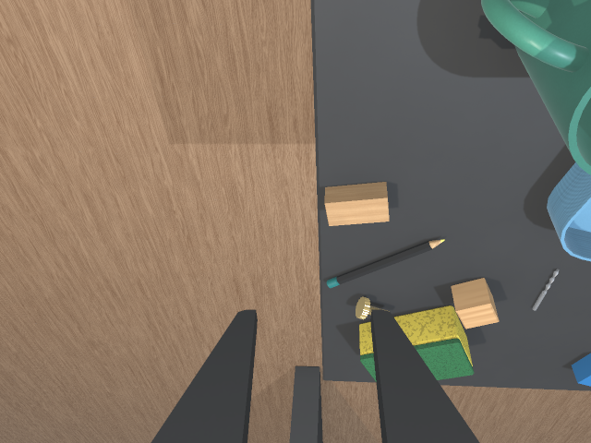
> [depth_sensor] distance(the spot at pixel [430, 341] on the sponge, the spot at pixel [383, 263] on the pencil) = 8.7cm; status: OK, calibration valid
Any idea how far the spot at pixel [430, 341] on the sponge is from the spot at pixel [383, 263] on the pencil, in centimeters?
8.7 cm.
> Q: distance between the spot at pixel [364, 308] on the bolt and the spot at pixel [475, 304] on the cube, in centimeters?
~9 cm.
